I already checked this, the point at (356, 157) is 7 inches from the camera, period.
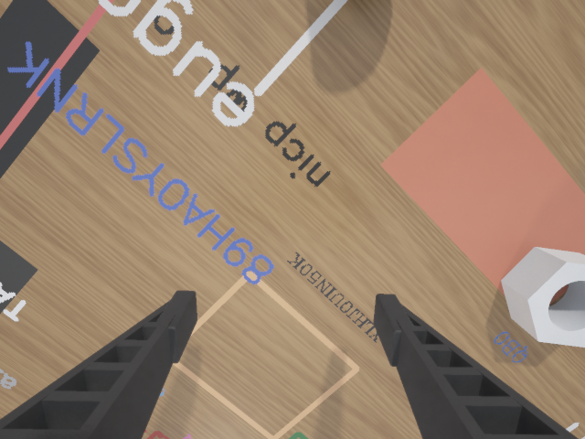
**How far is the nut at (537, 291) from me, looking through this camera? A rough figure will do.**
7 inches.

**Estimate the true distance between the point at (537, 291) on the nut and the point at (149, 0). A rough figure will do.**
9 inches.

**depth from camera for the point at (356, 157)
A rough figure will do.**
7 inches.

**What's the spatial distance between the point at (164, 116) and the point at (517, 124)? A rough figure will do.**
7 inches.

